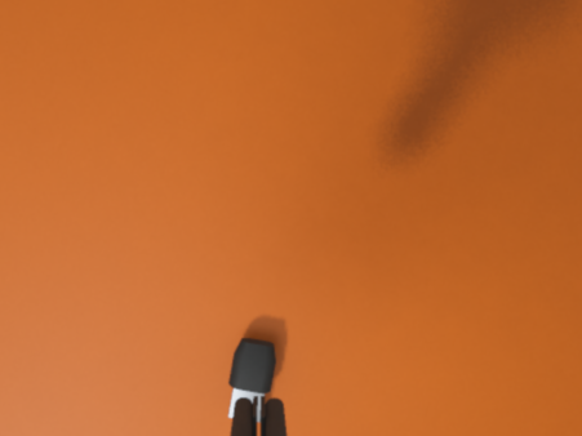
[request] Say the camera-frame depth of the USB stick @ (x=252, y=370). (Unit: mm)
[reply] 222 mm
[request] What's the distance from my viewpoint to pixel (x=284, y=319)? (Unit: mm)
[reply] 232 mm
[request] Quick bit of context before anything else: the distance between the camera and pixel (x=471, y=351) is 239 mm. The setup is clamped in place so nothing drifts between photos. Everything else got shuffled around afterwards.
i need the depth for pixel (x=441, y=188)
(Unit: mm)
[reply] 235 mm
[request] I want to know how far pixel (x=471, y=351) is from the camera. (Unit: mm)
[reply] 239 mm
